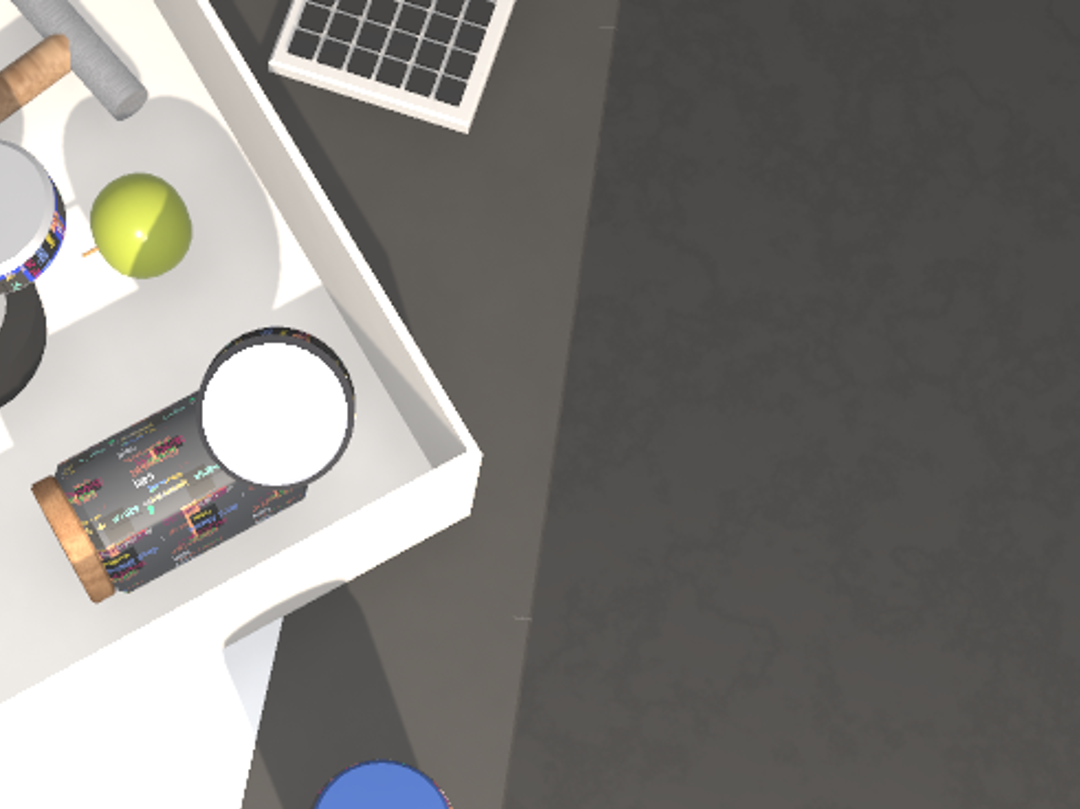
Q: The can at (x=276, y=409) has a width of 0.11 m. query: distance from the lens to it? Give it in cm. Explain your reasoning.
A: Physical size ≈ 11.0 cm (as stated)
Edges: (196, 408), (355, 408)
Size in the image = 355 - 196 = 159 px
Focal length ≈ 2170 px
Distance = focal length × physical size / size in the image = 2170 × 11.0 / 159 = 150.1 cm
